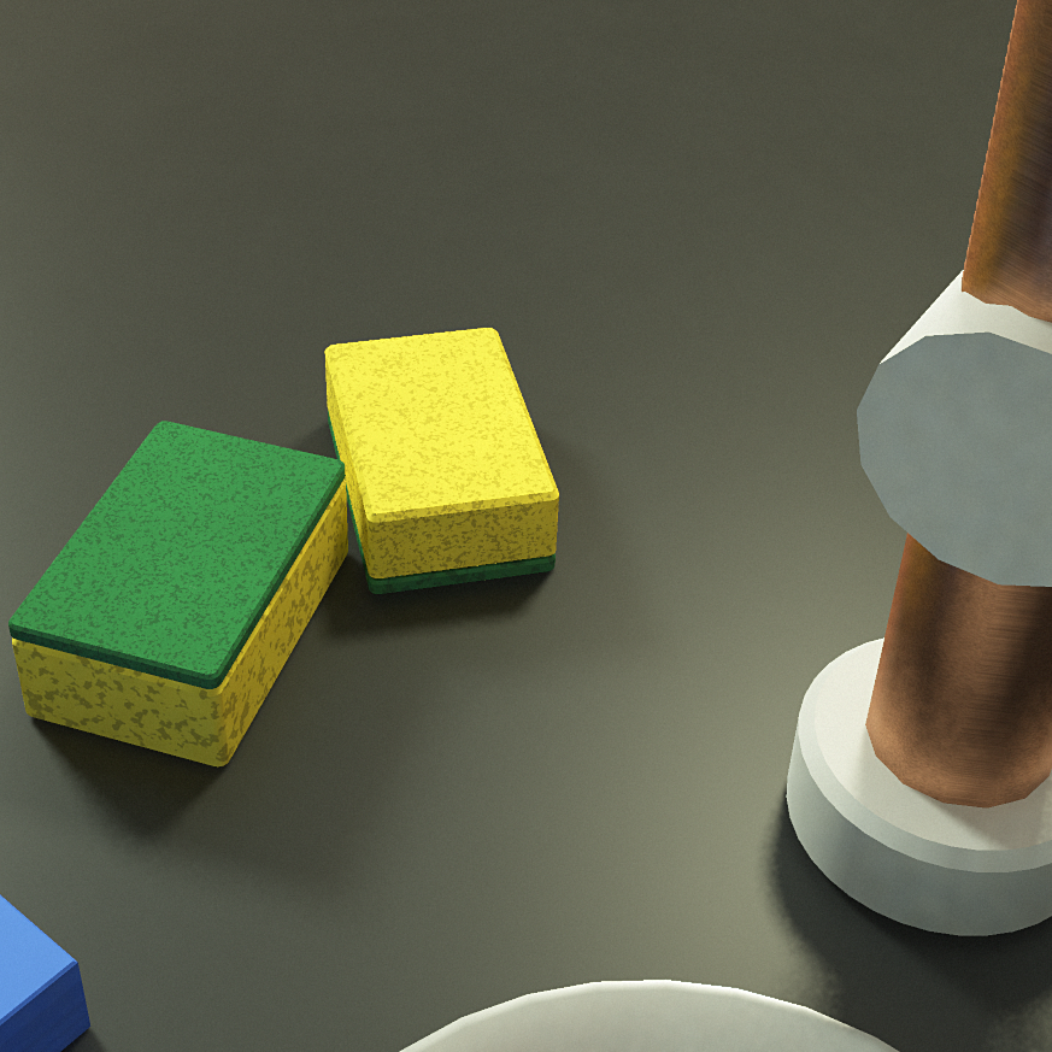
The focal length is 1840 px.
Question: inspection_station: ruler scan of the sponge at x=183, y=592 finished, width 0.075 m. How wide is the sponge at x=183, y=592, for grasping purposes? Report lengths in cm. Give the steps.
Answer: True span = 7.5 cm, as given
There's nothing to calculate: the width is 7.5 cm.
